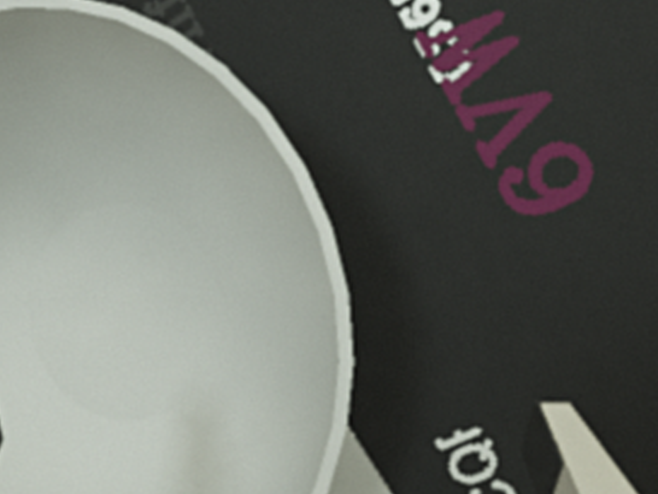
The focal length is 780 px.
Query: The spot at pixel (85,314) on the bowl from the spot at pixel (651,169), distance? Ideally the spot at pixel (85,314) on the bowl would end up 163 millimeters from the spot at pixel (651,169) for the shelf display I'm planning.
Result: 174 millimeters.
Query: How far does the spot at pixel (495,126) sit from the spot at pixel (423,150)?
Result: 21 millimeters.
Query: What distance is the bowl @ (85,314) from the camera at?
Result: 250 millimeters.
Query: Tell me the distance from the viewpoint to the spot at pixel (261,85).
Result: 239 millimeters.
